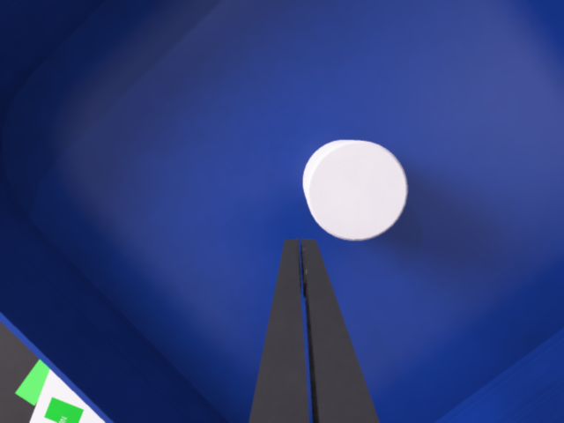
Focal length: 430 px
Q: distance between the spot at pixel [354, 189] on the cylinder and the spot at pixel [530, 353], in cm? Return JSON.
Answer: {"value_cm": 15.4}
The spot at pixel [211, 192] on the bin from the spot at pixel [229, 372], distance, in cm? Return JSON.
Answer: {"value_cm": 10.5}
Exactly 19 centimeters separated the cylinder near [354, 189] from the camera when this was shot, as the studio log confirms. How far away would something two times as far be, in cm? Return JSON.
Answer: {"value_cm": 38}
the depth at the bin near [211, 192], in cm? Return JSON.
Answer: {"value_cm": 23.7}
